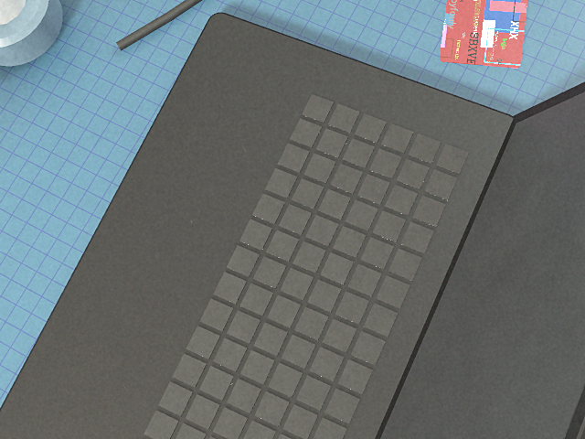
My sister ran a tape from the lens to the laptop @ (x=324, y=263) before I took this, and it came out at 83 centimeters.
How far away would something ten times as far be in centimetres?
830 centimeters.
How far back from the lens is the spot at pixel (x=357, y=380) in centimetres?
79.3 centimeters.
